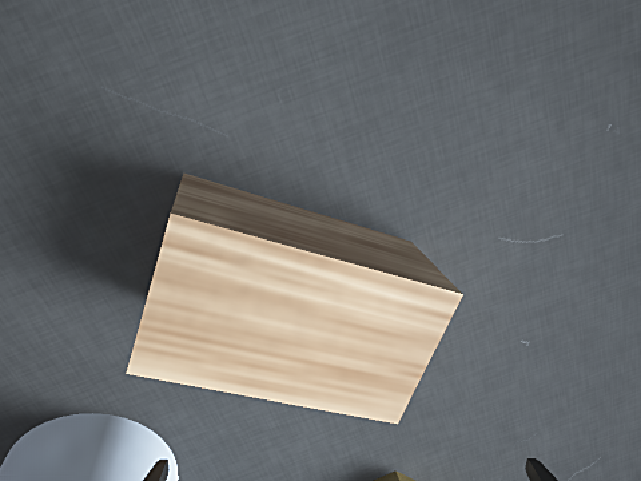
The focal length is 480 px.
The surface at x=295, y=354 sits 15.3cm from the camera.
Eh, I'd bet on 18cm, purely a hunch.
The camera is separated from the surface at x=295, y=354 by 15.3cm.
